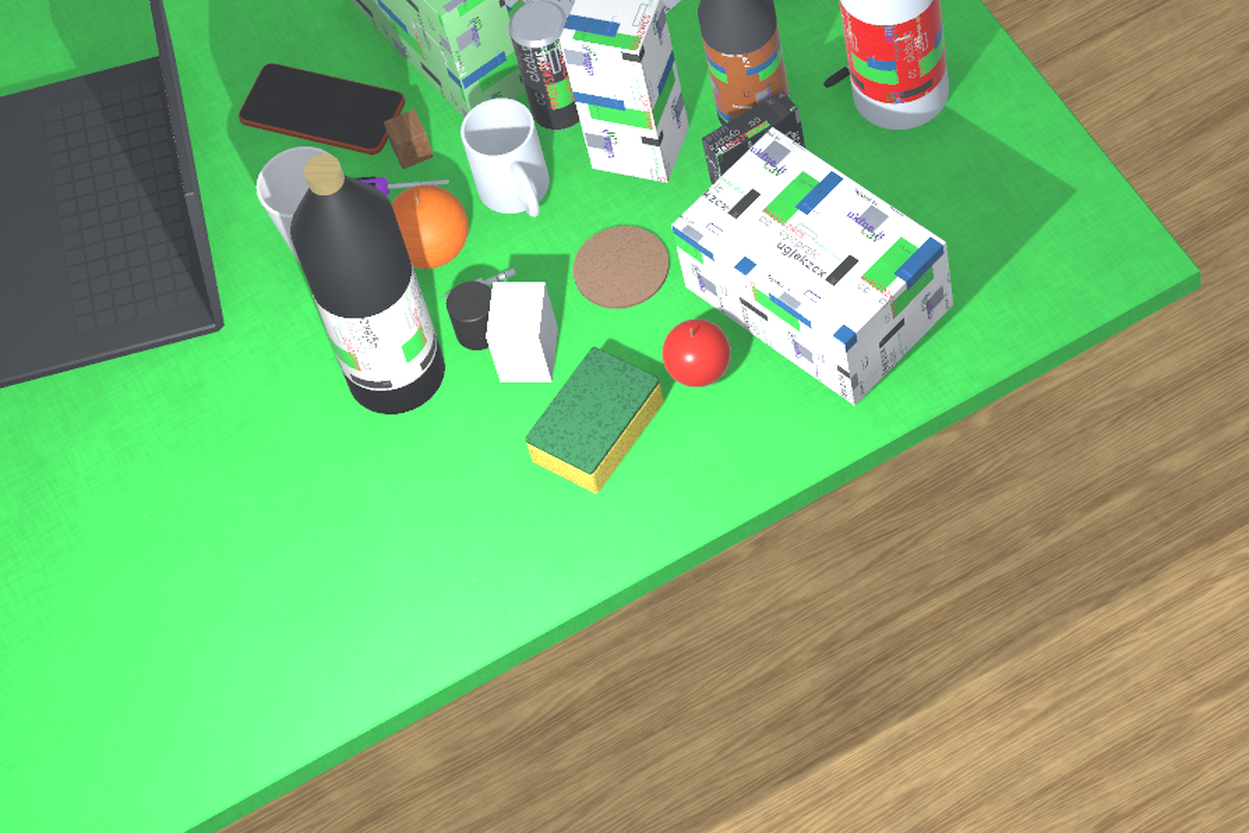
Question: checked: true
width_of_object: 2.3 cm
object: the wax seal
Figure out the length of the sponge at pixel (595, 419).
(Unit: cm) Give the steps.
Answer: Distance ≈ 303.2 cm
Edges: (556, 472), (633, 366)
Apparent span = √((633 − 556)² + (472 − 366)²) = 131 px
Focal length ≈ 3520 px
Physical span = distance × apparent span ÷ focal length = 303.2 × 131 ÷ 3520 = 11.3 cm
